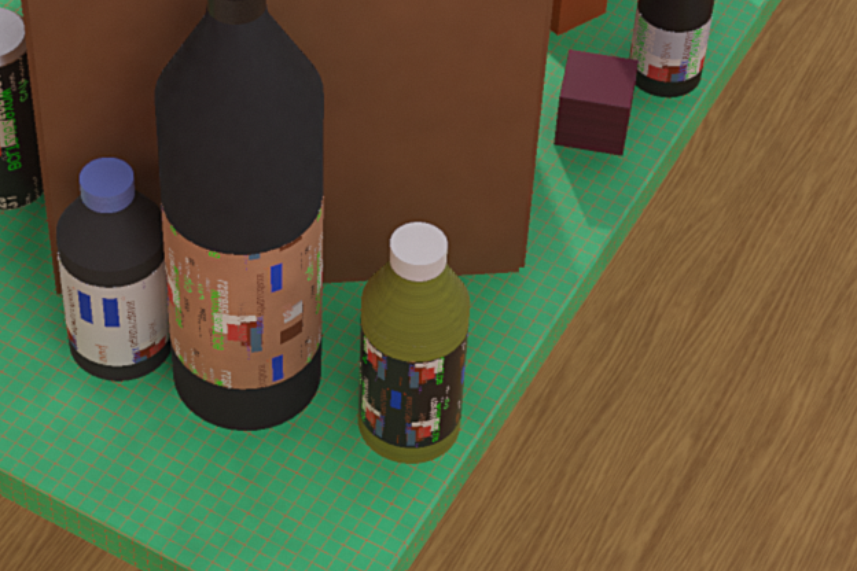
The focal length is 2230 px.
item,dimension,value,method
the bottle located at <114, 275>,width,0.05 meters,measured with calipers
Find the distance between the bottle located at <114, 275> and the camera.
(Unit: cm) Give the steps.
Physical size = 5.0 cm (as stated)
Endpoints: (61, 273), (164, 266)
Size in pixels = sqrt((164 - 61)^2 + (273 - 266)^2) = 103 px
Depth = focal length * physical size / size in pixels = 2230 * 5.0 / 103 = 108.3 cm
